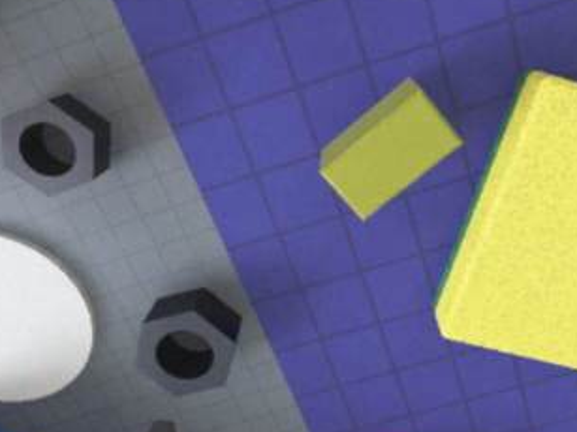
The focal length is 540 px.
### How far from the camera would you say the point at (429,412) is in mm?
Approximately 260 mm.

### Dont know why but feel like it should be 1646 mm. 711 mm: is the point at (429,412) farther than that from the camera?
No.

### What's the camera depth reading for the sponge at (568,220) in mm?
Approximately 193 mm.

